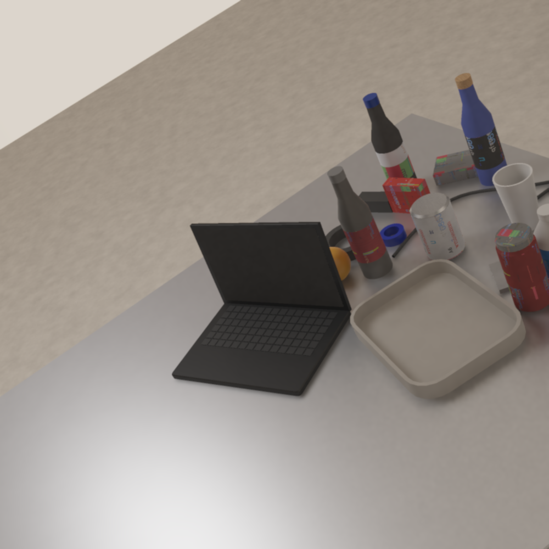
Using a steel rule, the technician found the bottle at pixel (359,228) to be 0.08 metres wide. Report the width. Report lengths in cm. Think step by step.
Physical size = 8.0 cm (your figure)
Answer: 8.0 cm
